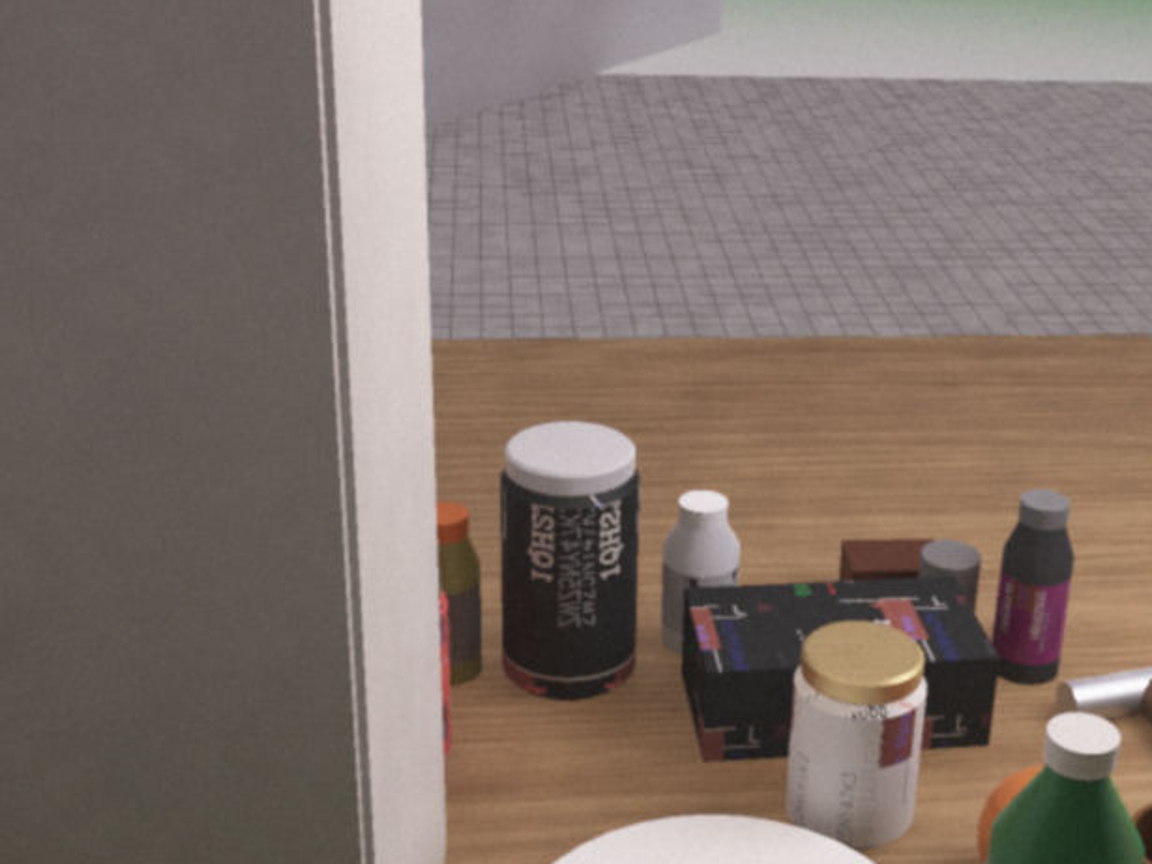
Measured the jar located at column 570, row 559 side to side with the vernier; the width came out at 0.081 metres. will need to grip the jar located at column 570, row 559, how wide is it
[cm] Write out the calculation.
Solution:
Physical span = 8.1 cm (your figure)
So the width is 8.1 cm.
